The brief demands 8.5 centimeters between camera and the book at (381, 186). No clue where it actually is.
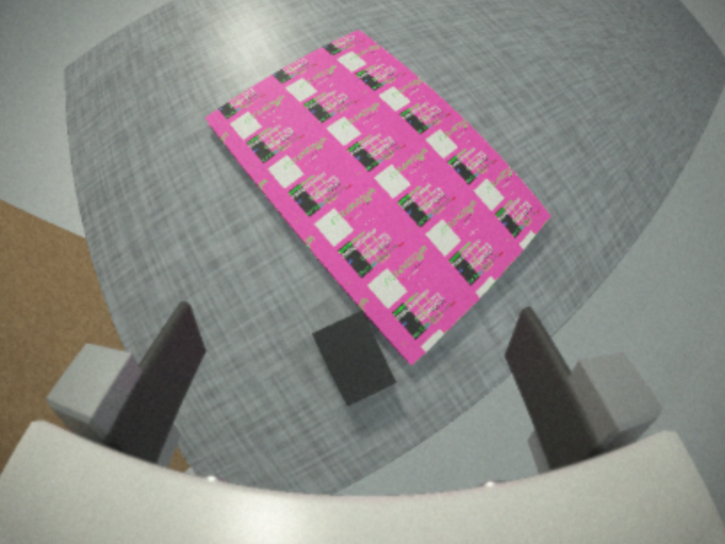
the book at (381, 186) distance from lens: 22.9 centimeters
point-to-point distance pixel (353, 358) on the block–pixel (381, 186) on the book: 12.1 centimeters
